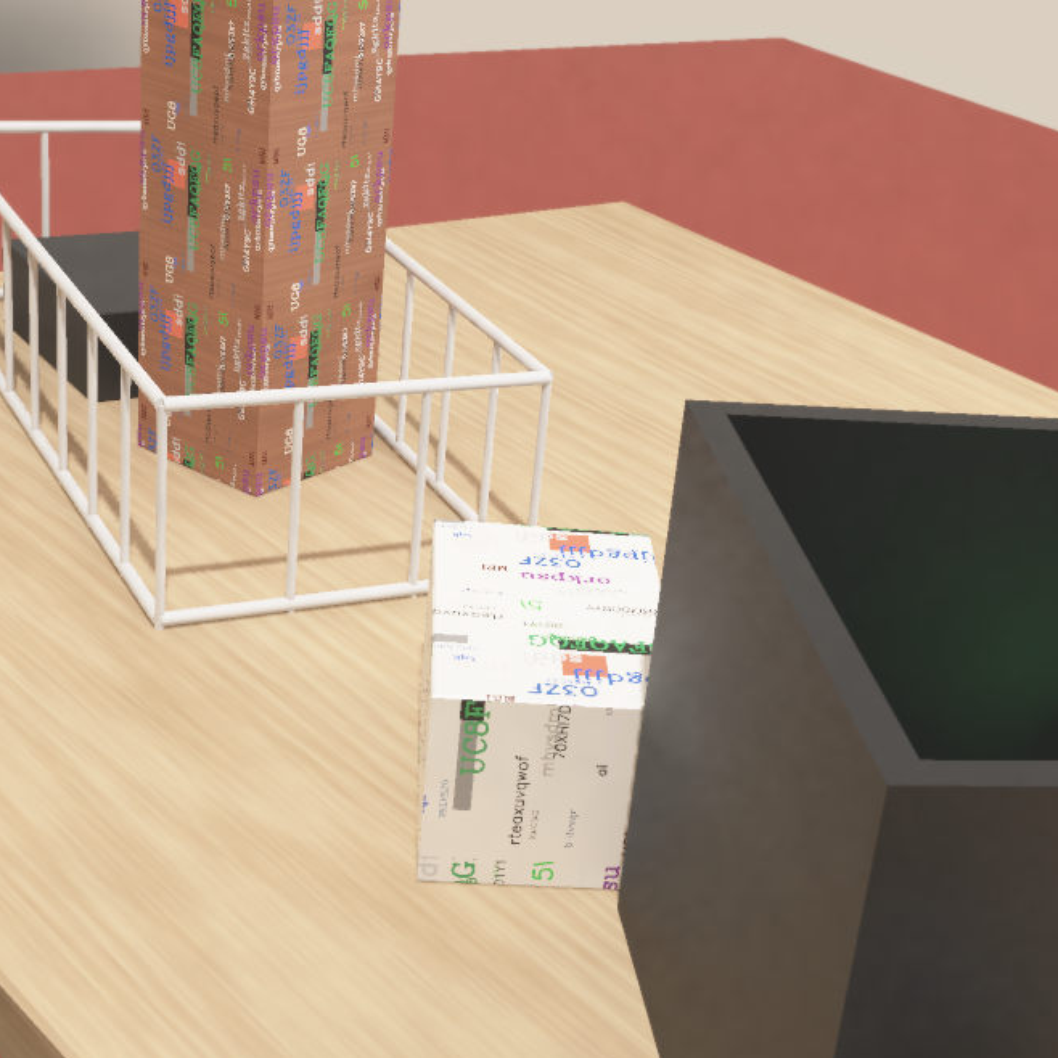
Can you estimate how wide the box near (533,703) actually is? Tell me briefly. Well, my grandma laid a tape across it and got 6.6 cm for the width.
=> Using the given value, 6.6 cm.
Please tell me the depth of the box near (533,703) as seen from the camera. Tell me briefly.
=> The depth is 61.2 cm.
